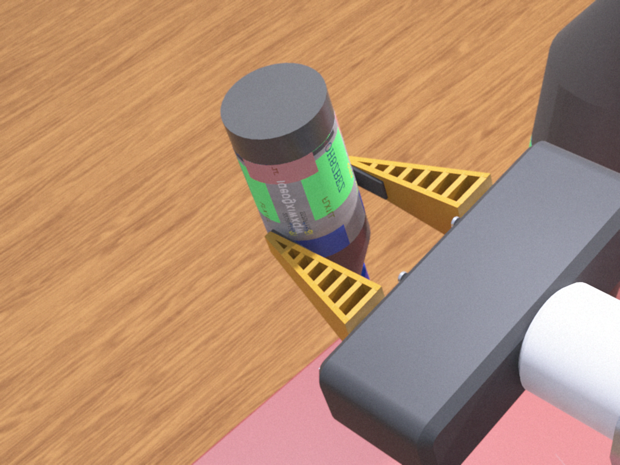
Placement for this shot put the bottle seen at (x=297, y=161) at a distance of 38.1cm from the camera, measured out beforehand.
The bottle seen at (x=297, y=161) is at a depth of 38.1cm.
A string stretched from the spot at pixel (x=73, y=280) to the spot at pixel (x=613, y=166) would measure 96.3cm.
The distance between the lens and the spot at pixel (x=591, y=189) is 37.4cm.
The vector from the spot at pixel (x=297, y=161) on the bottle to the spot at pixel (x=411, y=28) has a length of 138.6cm.
